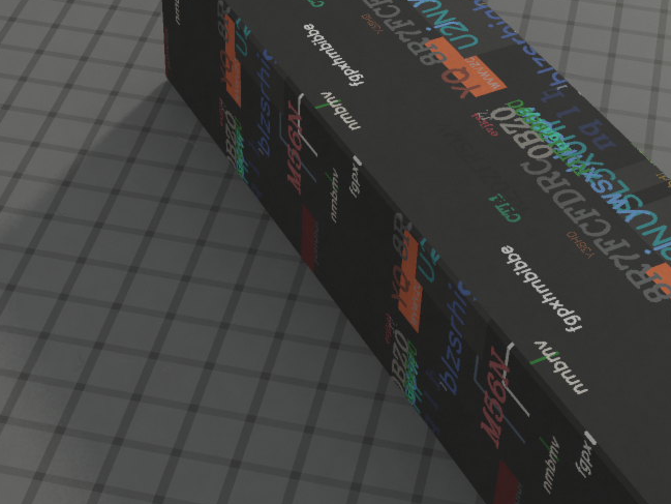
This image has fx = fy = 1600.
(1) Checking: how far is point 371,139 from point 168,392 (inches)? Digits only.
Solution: 2.4
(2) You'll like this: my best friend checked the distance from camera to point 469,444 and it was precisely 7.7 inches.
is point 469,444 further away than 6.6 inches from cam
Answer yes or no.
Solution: yes
